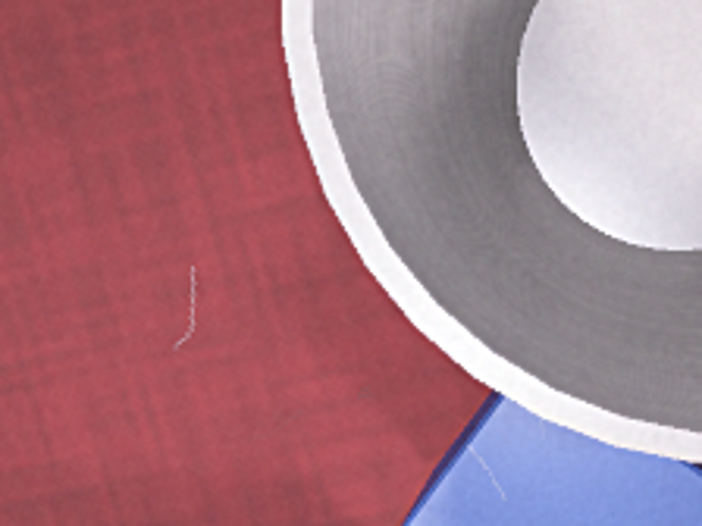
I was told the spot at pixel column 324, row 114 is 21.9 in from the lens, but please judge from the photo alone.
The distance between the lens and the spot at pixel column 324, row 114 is 3.6 in.
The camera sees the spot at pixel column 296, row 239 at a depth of 6.9 in.
